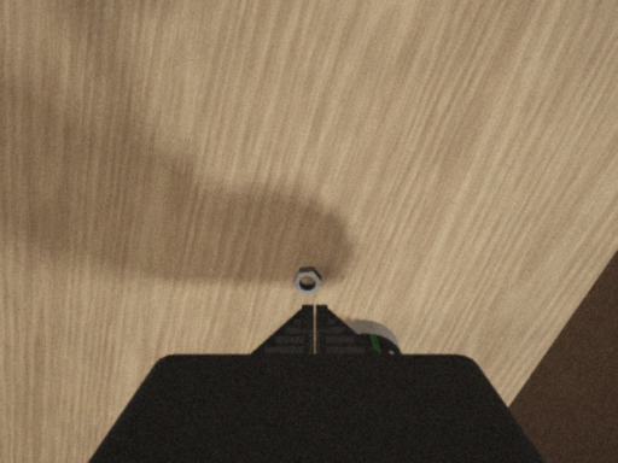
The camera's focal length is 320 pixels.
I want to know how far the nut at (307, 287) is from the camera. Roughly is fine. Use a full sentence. Relative to the camera, the nut at (307, 287) sits at a depth of 22 cm.
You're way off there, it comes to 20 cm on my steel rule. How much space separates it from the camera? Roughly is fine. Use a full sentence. Along the camera's viewing axis, the nut at (307, 287) is 20 cm out.
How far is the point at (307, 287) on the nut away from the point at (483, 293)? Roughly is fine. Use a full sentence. The 3D distance between the point at (307, 287) on the nut and the point at (483, 293) comes to 11 cm.
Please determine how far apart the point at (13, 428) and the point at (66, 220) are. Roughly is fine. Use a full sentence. A straight line from the point at (13, 428) to the point at (66, 220) would be 19 cm long.
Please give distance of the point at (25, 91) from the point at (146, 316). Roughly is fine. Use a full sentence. The distance from the point at (25, 91) to the point at (146, 316) is 14 cm.
